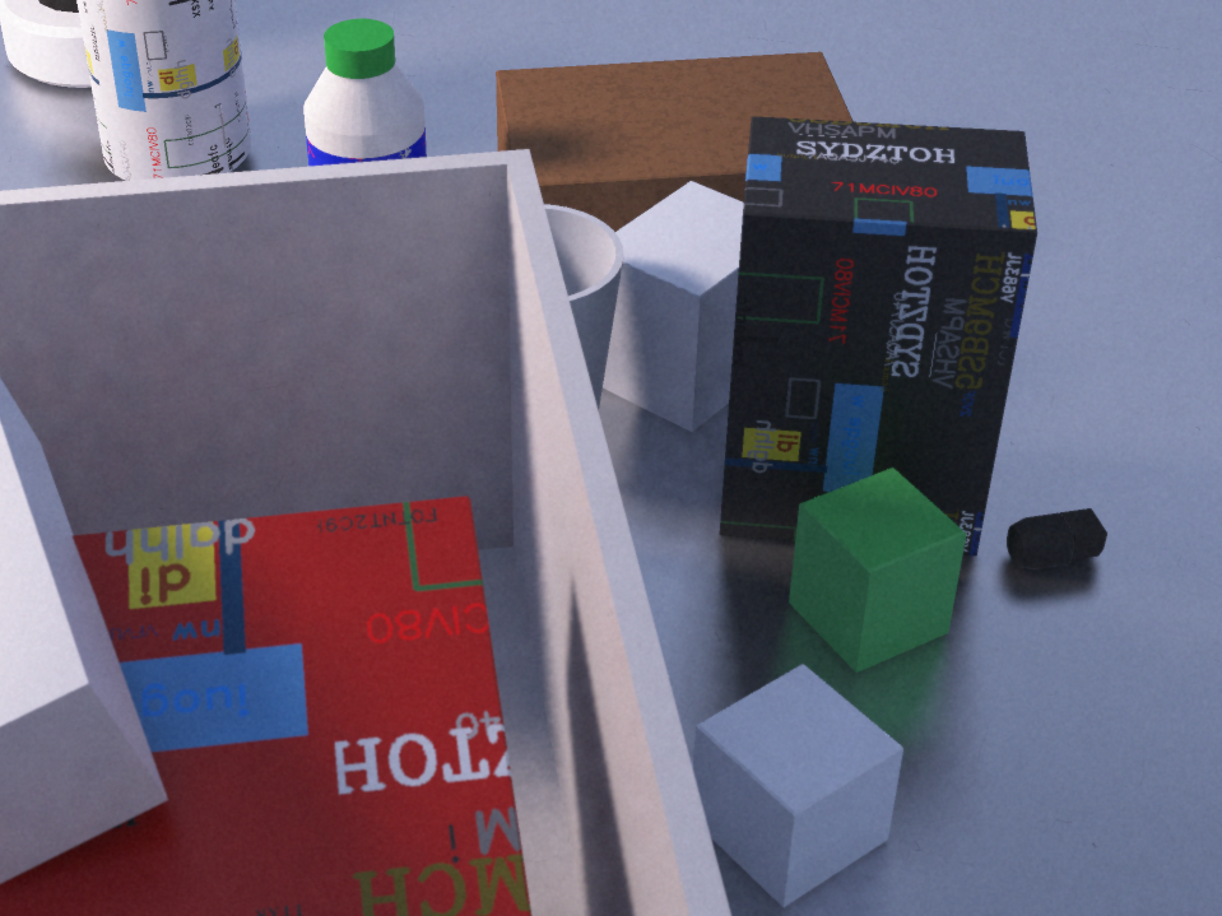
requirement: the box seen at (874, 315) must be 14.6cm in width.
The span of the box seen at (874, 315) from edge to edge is 9.6cm.
